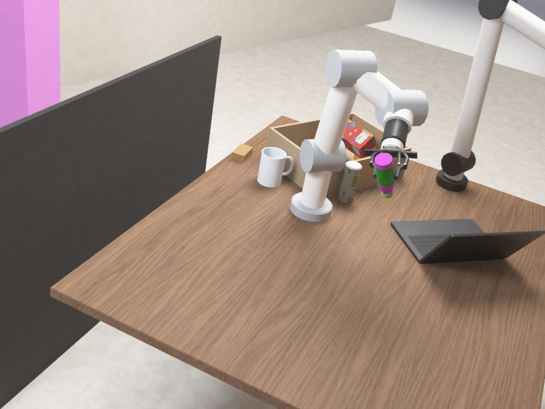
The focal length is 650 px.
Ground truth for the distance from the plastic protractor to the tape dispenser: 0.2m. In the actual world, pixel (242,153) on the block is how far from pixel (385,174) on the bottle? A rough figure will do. 0.8m.
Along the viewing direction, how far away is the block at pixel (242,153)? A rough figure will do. 2.2m.
